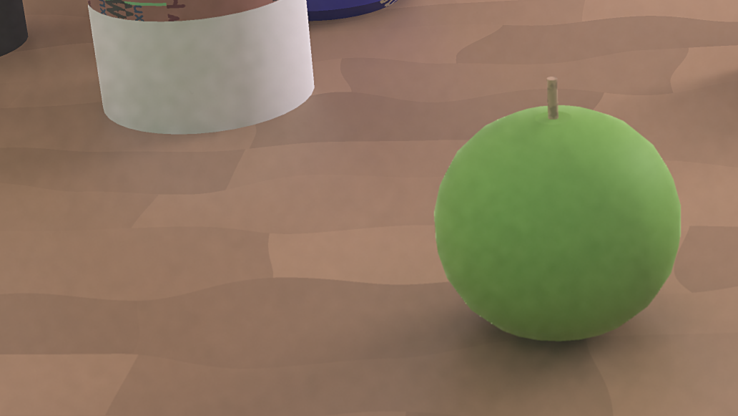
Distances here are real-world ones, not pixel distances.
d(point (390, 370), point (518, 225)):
5.2 centimetres
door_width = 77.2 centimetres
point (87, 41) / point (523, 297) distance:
32.4 centimetres
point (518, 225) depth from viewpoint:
39.7 centimetres
